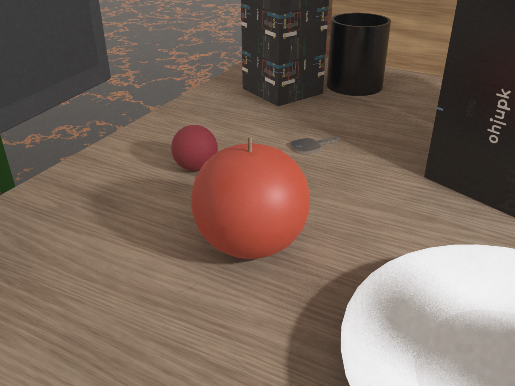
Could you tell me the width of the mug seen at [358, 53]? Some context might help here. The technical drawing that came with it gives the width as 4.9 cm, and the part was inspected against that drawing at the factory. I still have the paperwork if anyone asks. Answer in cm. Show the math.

Real span ≈ 4.9 cm (as stated)
There's nothing to calculate: the width is 4.9 cm.
